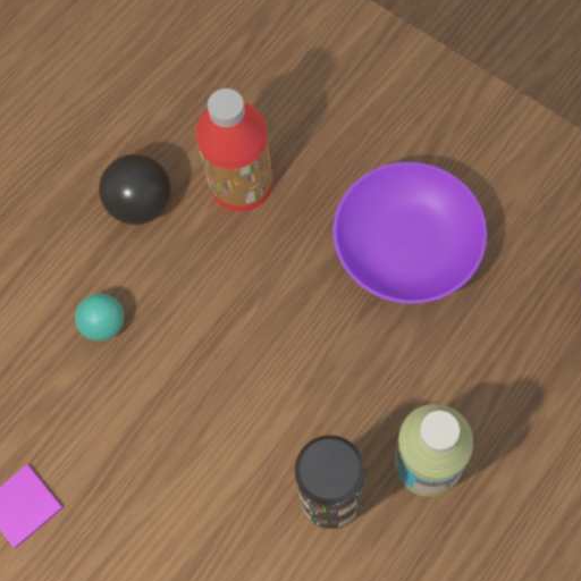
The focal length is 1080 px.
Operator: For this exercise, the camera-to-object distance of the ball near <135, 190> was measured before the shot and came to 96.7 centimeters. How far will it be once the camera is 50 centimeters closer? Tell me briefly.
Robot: That comes to 46.7 centimeters.
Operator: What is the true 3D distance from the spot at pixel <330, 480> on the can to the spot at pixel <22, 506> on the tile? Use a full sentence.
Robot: Between the spot at pixel <330, 480> on the can and the spot at pixel <22, 506> on the tile, the distance is 28.9 centimeters.
